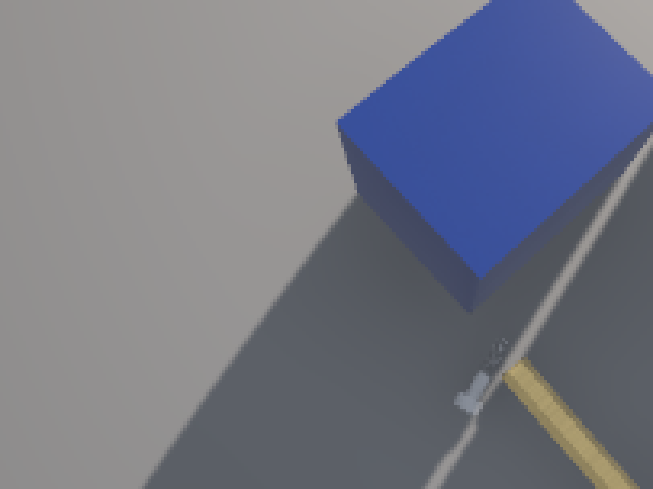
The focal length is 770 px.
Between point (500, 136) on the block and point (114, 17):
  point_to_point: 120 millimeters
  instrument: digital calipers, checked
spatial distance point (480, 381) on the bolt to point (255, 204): 66 millimeters
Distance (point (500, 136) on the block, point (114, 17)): 120 millimeters
